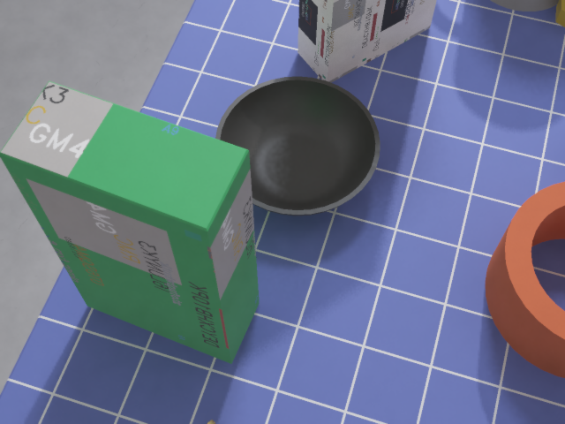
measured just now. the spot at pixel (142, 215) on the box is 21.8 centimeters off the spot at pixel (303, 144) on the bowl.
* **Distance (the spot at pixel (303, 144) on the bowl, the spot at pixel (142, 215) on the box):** 21.8 centimeters
